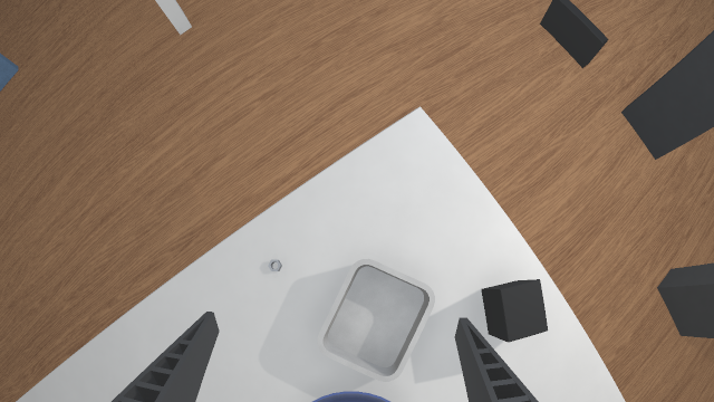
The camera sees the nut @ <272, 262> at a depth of 48.3 cm.
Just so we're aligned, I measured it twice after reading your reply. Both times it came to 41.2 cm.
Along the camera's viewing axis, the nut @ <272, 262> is 41.2 cm out.
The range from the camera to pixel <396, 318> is 39.1 cm.
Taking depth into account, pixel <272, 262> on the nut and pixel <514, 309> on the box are 27.5 cm apart.
